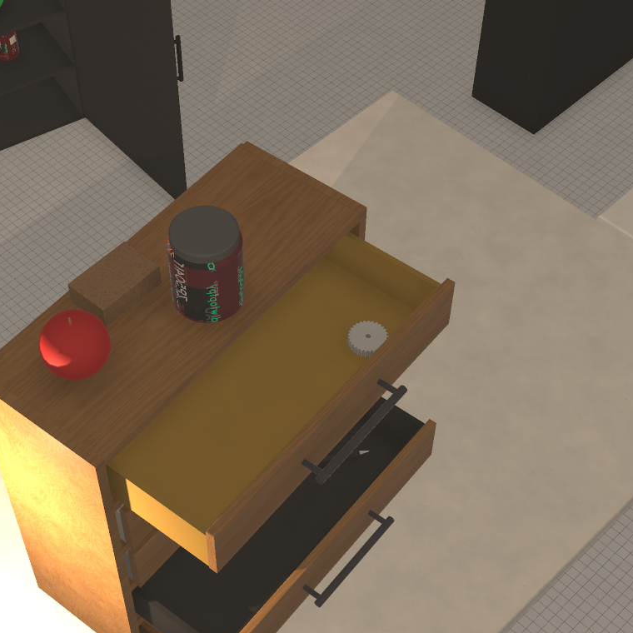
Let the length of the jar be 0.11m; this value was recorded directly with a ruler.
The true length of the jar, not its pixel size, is 0.11m.
